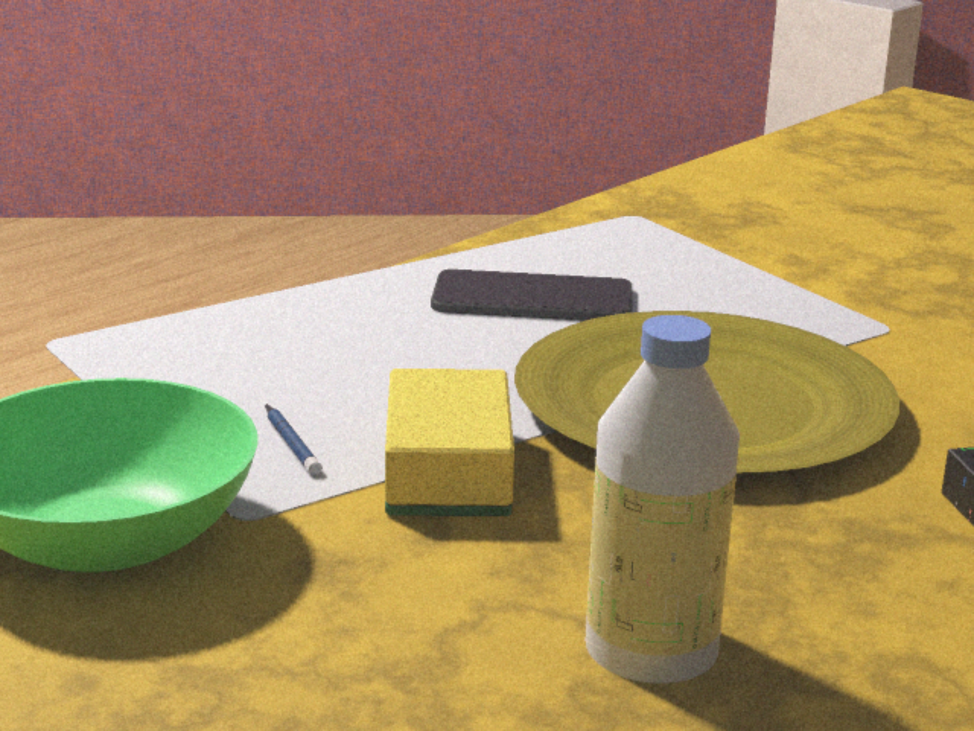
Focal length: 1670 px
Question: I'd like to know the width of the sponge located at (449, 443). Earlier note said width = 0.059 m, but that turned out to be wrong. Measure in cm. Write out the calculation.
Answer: Distance from the camera ≈ 89.9 cm
Edge pixels: (385, 442), (513, 442)
Size in the image = 513 - 385 = 128 px
Physical size = distance from the camera × size in the image / focal length = 89.9 × 128 / 1670 = 6.9 cm
